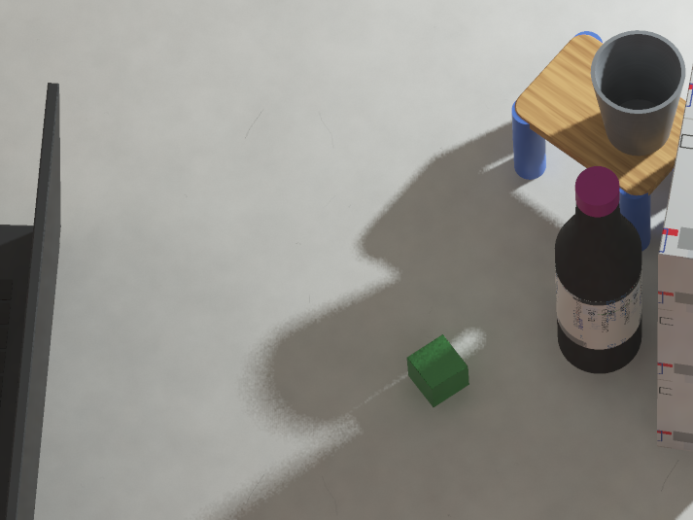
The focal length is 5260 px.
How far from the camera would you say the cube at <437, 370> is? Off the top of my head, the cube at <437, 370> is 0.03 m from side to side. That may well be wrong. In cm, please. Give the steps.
Actual size ≈ 3.7 cm
Edge pixels: (416, 385), (460, 356)
Size in the image = sqrt((460 - 416)^2 + (385 - 356)^2) = 53 px
Depth = focal length * actual size / size in the image = 5260 * 3.7 / 53 = 367.2 cm
